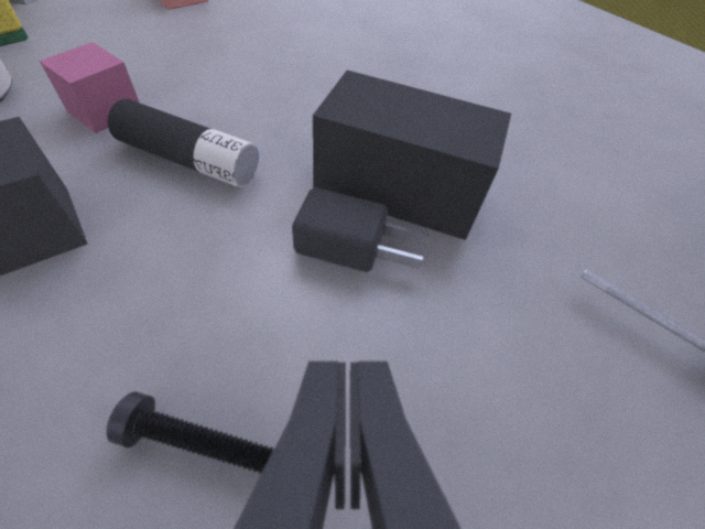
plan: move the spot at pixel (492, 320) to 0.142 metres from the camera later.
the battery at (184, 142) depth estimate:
0.183 metres.
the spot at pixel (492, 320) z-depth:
0.161 metres.
